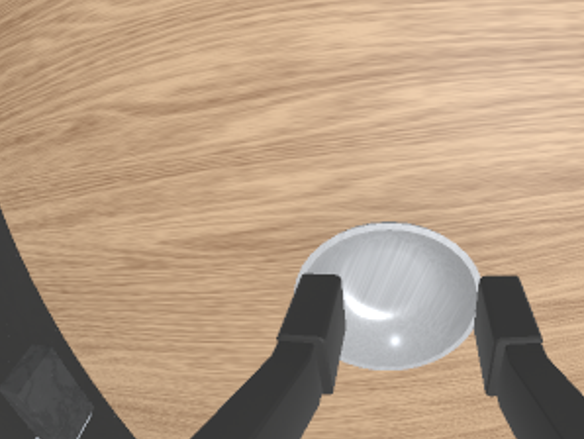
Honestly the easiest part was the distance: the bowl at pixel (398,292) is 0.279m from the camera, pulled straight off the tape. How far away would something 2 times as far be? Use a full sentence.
That would be 0.558m.
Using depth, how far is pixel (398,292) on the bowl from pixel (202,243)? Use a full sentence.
Going straight from pixel (398,292) on the bowl to pixel (202,243) covers 0.142m.
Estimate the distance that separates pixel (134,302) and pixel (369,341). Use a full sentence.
In the real scene, pixel (134,302) and pixel (369,341) are separated by 0.201m, point to point.
